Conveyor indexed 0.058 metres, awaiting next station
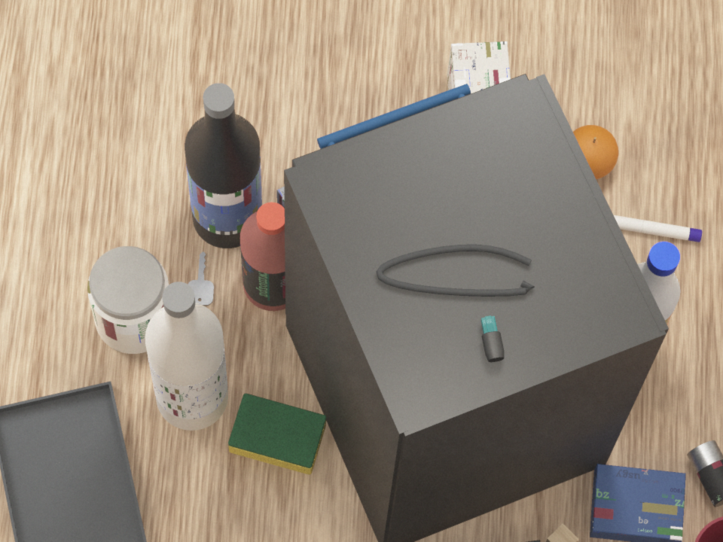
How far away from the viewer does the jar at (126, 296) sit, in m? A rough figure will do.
~2.3 metres
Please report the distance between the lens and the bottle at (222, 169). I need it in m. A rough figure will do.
~2.3 metres
